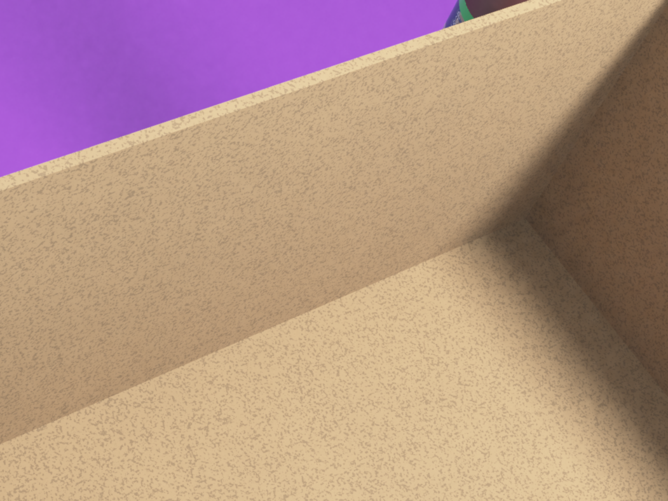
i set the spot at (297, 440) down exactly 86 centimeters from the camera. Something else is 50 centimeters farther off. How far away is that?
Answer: 136 centimeters
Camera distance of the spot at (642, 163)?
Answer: Around 91.2 centimeters
